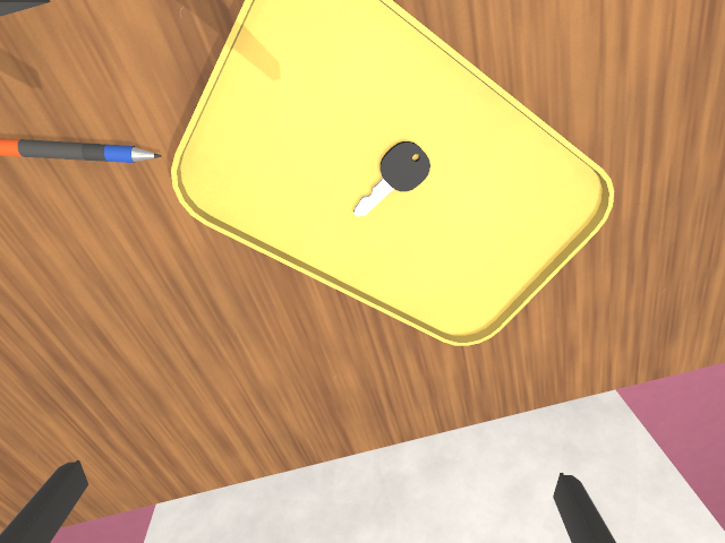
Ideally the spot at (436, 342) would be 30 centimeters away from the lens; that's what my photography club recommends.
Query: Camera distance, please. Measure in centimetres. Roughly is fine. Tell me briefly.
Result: Roughly 31 centimeters from the viewpoint.
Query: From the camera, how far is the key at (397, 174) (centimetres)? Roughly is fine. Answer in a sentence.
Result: I'd say 23 centimeters.
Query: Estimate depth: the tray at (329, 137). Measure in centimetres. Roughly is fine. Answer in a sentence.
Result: That's 22 centimeters.
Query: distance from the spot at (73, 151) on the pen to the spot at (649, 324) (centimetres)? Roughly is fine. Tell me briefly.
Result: Straight line: 37 centimeters.
